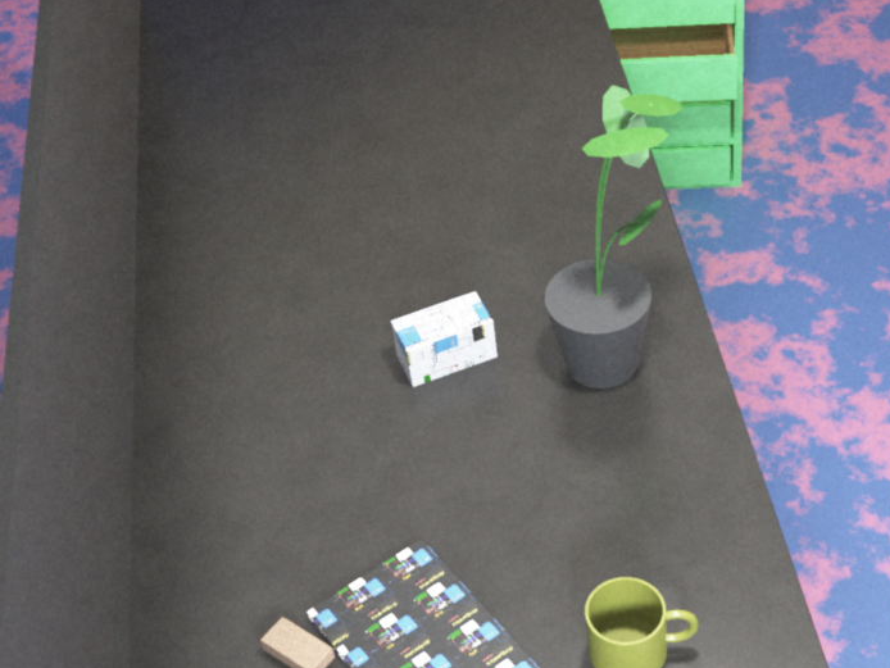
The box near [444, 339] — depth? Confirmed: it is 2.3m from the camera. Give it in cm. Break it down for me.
Depth = 230.0 cm (from the question)
So the depth is 230.0 cm.
